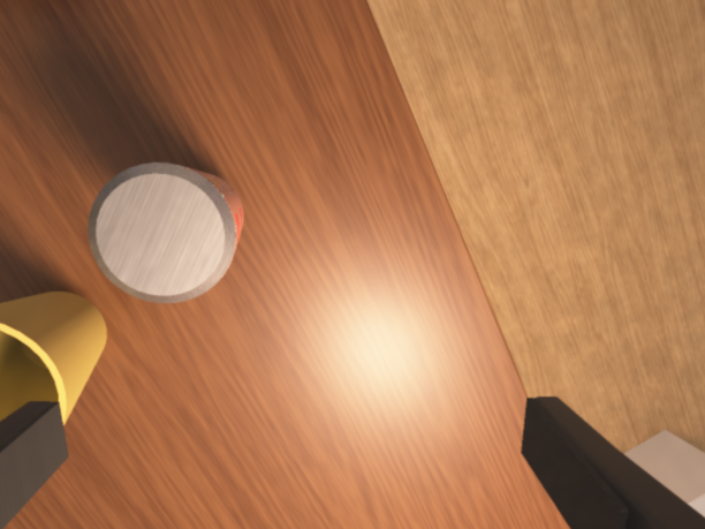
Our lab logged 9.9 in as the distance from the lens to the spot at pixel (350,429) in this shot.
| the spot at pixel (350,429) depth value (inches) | 9.9 |
